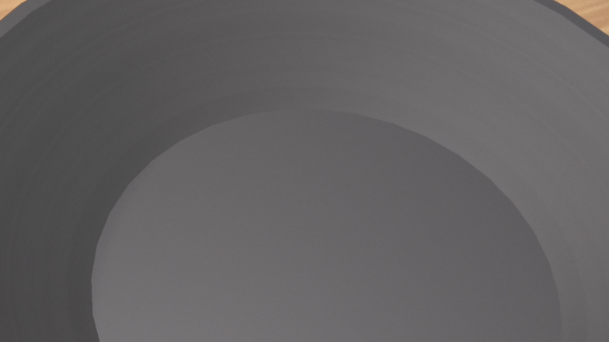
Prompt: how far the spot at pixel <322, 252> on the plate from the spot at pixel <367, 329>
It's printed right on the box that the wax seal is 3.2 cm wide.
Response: About 1.8 cm.

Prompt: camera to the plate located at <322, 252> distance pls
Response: Looks like 24.6 cm.

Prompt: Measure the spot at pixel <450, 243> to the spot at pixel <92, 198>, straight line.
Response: My estimate is 6.9 cm.

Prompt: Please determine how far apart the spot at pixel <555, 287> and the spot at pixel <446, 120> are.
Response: That's roughly 4.3 cm.

